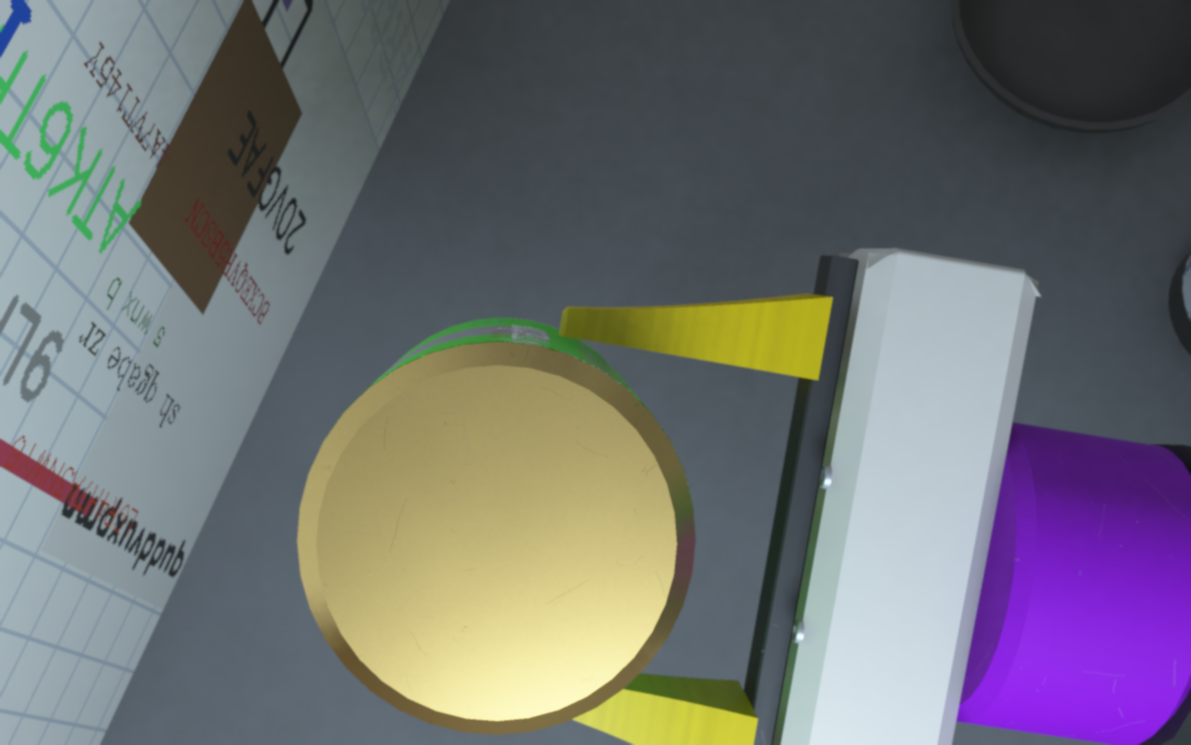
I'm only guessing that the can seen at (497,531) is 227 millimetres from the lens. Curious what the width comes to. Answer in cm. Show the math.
Depth ≈ 26.9 cm
Edges: (357, 677), (637, 397)
Size in the image = sqrt((637 - 357)^2 + (677 - 397)^2) = 396 px
Focal length ≈ 1450 px
Real size = depth * size in the image / focal length = 26.9 * 396 / 1450 = 7.3 cm
